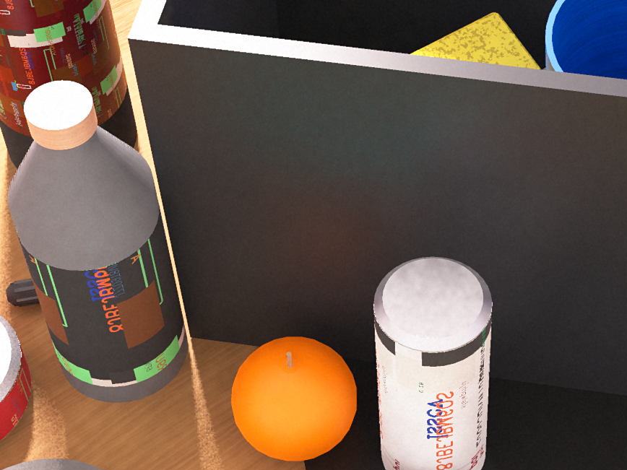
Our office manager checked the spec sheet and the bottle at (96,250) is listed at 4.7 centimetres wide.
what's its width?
4.7 centimetres wide.
